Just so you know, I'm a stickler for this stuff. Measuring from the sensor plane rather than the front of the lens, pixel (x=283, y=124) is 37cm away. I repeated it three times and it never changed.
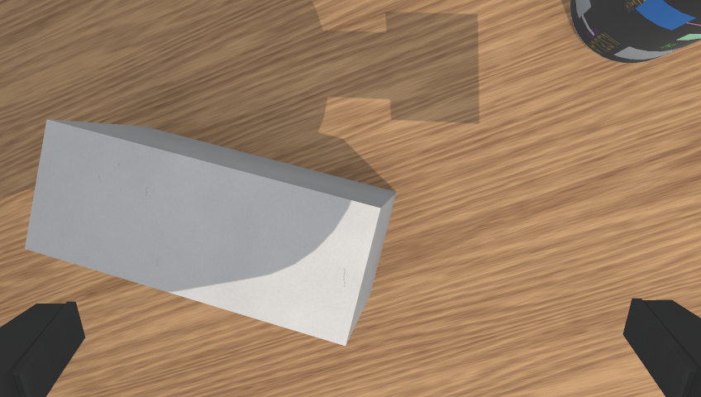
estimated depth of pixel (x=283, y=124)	37cm
